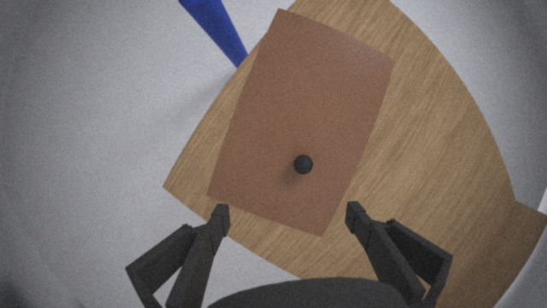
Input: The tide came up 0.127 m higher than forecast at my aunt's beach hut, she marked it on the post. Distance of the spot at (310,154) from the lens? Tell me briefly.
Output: 0.42 m.
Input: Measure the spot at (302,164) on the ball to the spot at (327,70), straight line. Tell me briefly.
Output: approx 0.2 m
